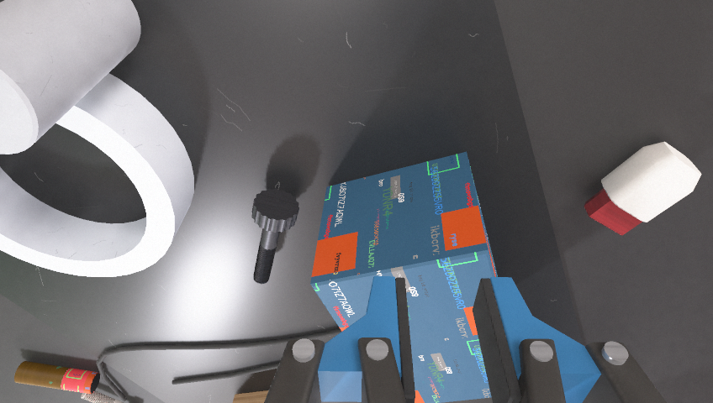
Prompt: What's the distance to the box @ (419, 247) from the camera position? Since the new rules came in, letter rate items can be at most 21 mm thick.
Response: 149 mm

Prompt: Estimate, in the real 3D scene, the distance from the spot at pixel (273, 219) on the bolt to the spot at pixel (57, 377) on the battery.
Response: 239 mm

